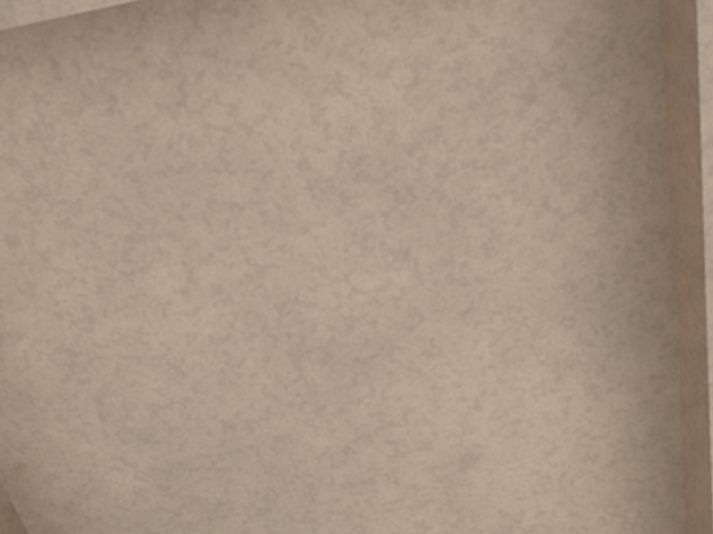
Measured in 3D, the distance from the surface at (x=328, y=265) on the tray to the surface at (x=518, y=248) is 31 mm.
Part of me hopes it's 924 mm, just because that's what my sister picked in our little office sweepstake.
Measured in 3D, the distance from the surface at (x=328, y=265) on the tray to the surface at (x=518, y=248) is 31 mm.
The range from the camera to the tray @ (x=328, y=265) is 139 mm.
